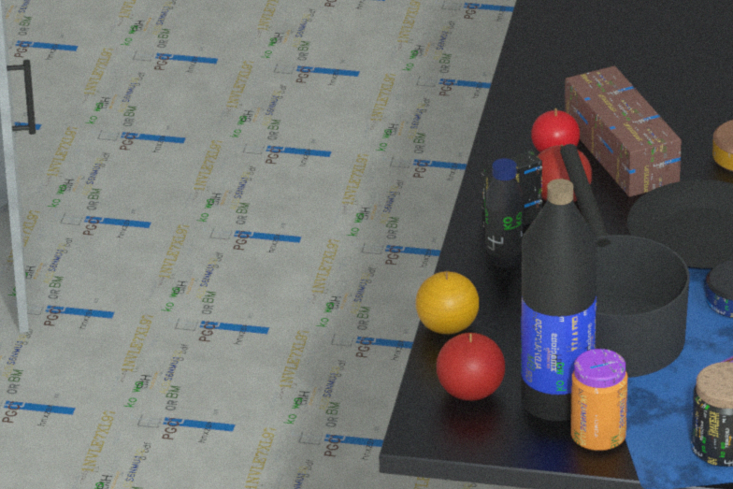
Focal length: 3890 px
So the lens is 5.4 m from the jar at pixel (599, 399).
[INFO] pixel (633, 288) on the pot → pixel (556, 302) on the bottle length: 0.36 m
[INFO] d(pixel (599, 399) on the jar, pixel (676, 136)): 0.69 m
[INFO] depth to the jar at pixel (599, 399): 5.4 m
